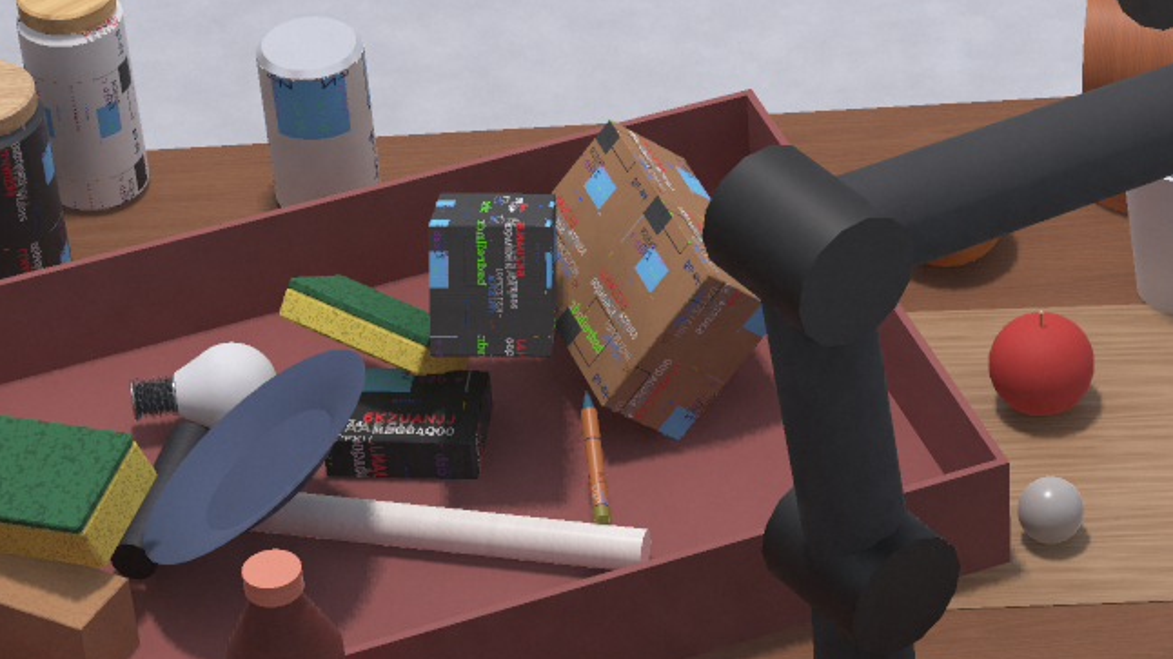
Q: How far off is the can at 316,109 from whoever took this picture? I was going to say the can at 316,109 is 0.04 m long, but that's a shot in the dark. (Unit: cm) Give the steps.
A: True size: about 11.1 cm
Endpoints: (305, 17), (329, 195)
Apparent size = sqrt((329 - 305)^2 + (195 - 17)^2) = 180 px
Focal length: about 4390 px
Distance from the camera = focal length * true size / apparent size = 4390 * 11.1 / 180 = 270.7 cm
